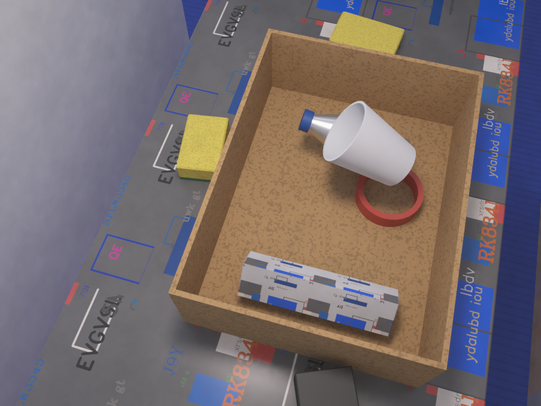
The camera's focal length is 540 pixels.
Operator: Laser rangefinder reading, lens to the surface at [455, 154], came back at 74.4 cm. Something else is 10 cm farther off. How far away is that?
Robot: That would be 84.4 cm.
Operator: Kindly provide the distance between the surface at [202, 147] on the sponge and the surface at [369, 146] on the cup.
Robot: Straight line: 25.4 cm.
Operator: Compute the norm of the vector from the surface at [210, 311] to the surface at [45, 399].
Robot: I get 23.7 cm.
